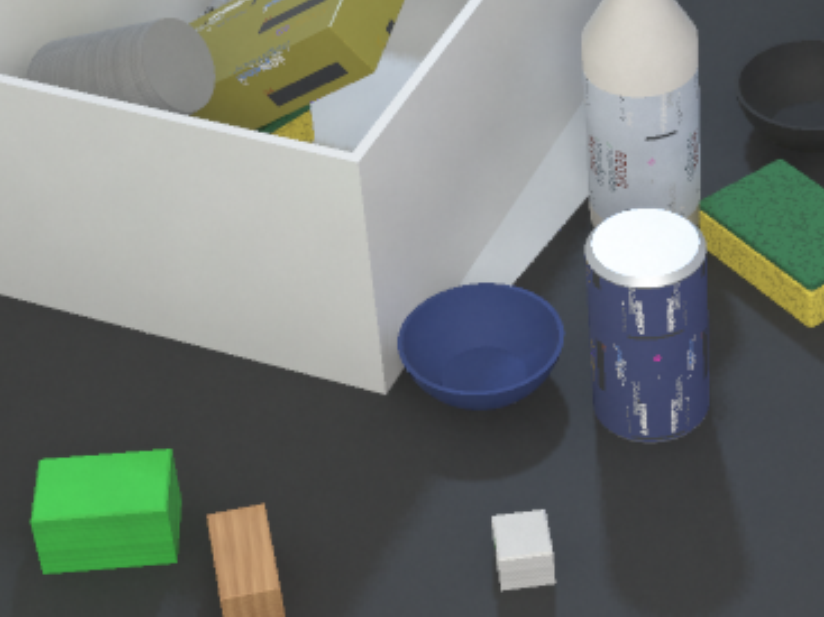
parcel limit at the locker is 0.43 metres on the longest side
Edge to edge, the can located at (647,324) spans 0.06 metres.
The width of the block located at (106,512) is 0.08 metres.
